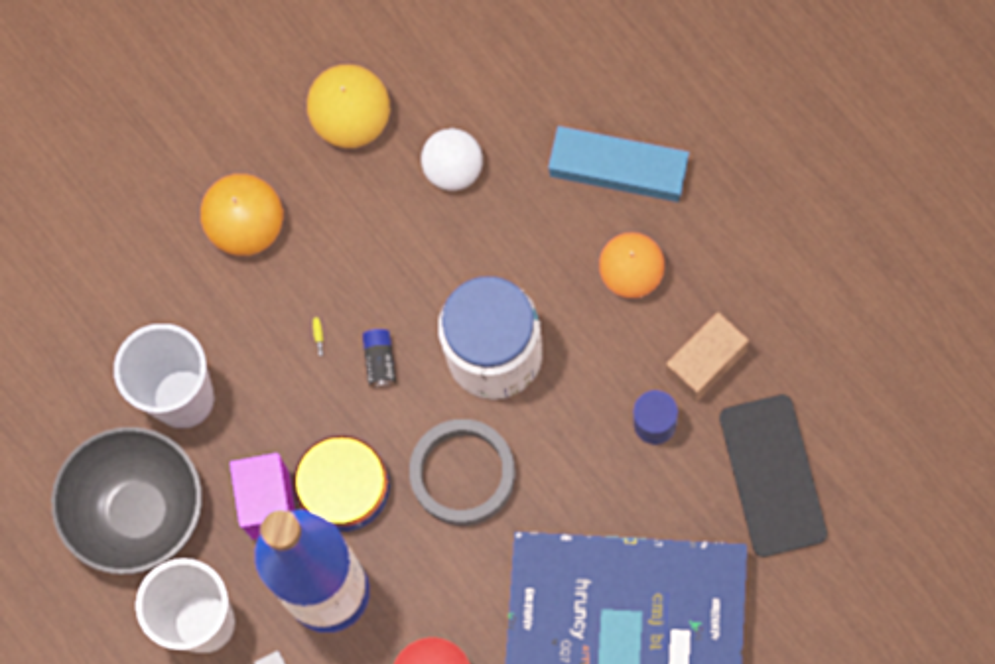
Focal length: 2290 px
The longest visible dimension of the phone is 14 cm.
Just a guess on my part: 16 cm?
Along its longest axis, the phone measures 14 cm.
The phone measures 7 cm across.
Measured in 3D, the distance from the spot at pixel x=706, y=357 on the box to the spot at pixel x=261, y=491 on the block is 42 cm.
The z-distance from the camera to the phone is 212 cm.
